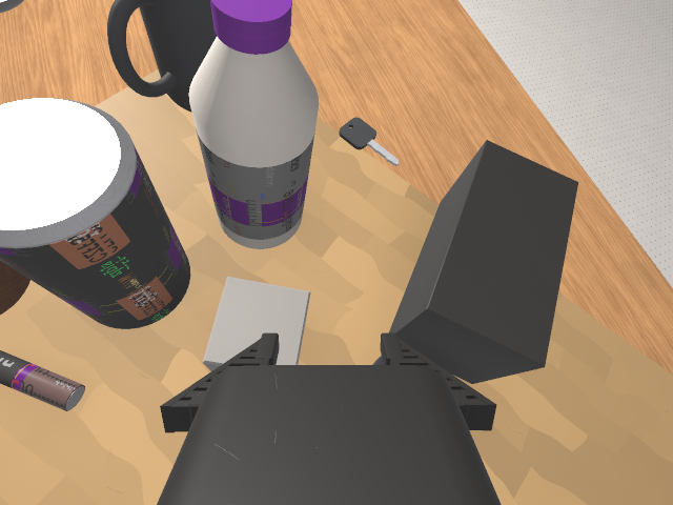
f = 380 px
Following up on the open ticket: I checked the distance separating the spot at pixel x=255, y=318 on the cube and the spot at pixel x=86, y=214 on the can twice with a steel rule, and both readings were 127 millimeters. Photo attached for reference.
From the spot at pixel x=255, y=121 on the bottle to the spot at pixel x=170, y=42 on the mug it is 193 millimeters.
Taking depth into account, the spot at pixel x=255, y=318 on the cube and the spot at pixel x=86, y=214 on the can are 127 millimeters apart.
